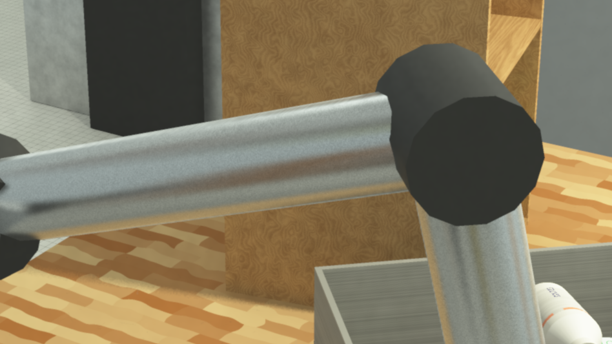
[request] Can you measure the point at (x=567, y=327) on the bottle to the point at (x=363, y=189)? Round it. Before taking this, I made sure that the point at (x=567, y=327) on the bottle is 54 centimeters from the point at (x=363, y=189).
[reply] Straight line: 54 centimeters.
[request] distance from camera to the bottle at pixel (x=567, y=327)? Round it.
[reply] That's 146 centimeters.
